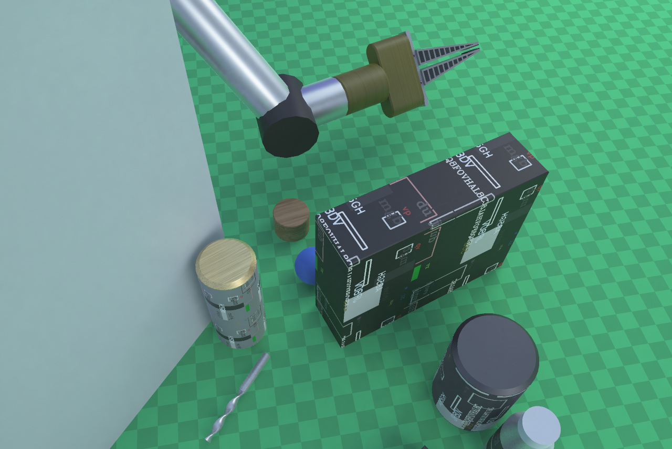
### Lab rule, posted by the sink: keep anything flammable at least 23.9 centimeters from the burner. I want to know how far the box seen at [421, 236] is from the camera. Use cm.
49 cm.

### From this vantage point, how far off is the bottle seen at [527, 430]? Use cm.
44.9 cm.

